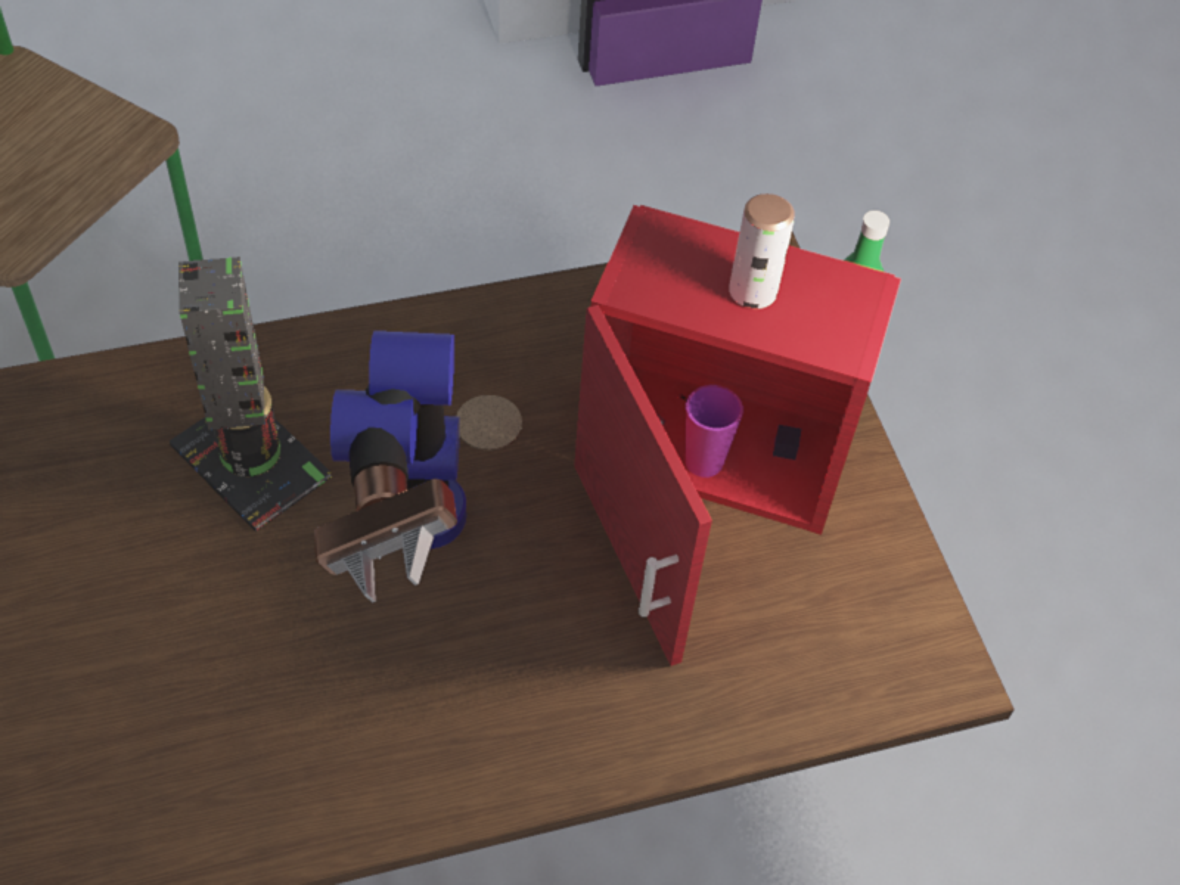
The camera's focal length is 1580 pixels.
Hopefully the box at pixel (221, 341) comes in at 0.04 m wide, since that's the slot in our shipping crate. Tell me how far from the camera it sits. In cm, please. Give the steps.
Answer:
Physical size ≈ 7.2 cm
Opposite edges: (189, 349), (254, 336)
Apparent size = √((254 - 189)² + (349 - 336)²) = 66 px
Distance from the camera = focal length · physical size / apparent size = 1580 · 7.2 / 66 = 172.4 cm
